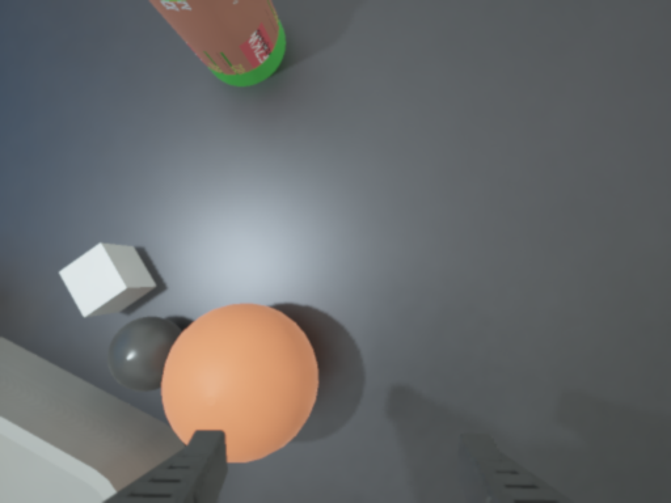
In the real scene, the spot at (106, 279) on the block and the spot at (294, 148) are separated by 126 millimeters, point to point.
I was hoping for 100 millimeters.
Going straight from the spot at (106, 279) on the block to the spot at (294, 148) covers 126 millimeters.
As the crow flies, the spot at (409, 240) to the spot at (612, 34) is 155 millimeters.
